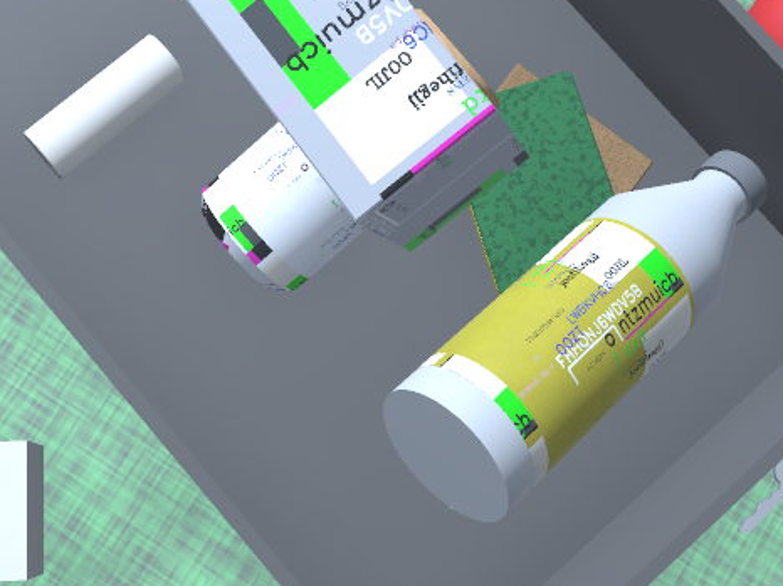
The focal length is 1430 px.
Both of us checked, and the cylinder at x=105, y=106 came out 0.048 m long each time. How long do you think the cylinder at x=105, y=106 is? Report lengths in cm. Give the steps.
Actual size = 4.8 cm (from the question)
So the length is 4.8 cm.
